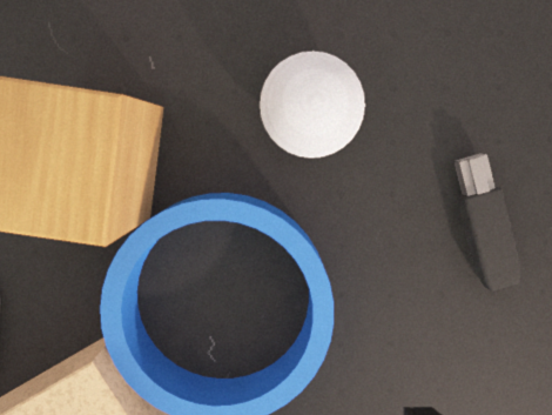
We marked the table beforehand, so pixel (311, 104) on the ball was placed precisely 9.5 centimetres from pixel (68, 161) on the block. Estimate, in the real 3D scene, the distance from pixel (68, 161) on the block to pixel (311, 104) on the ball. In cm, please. 9.5
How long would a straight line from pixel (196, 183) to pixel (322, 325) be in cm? 9.2
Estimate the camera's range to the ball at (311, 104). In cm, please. 20.6
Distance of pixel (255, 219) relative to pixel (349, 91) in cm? 6.9
